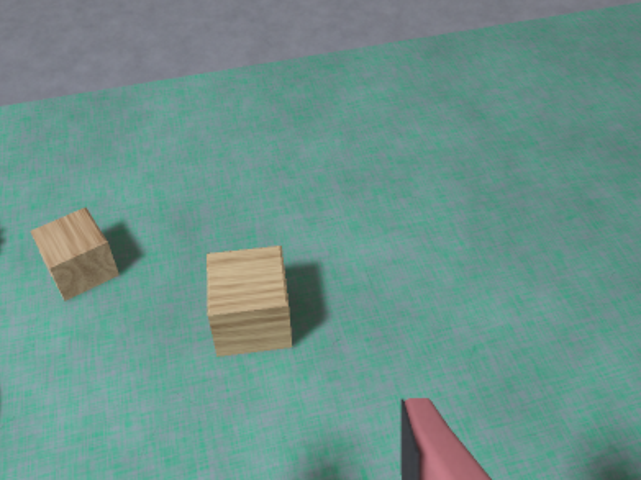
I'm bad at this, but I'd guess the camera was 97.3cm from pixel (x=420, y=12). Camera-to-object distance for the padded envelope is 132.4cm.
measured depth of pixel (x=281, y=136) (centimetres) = 47.7
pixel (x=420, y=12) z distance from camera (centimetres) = 209.4
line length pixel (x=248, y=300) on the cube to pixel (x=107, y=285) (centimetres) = 9.9
